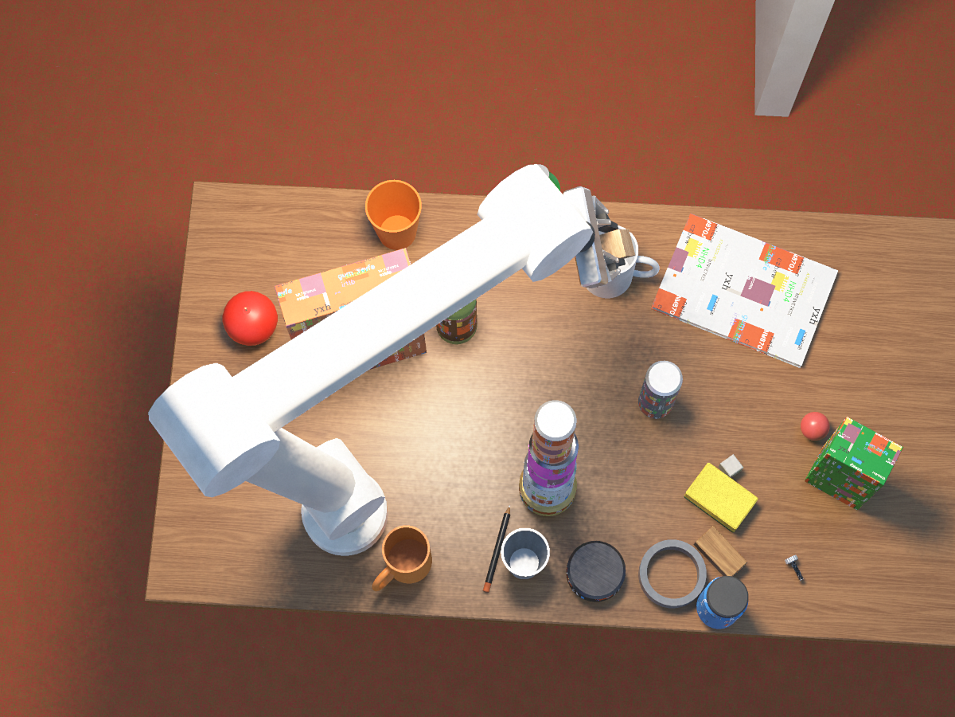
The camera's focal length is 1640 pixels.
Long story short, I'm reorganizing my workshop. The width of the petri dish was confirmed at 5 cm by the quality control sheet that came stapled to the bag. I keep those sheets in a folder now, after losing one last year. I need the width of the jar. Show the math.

Depth ≈ 227.8 cm
Opposite edges: (706, 586), (738, 617)
Span in pixels = √((738 - 706)² + (617 - 586)²) = 45 px
True span = depth × span in pixels / focal length = 227.8 × 45 / 1640 = 6.3 cm
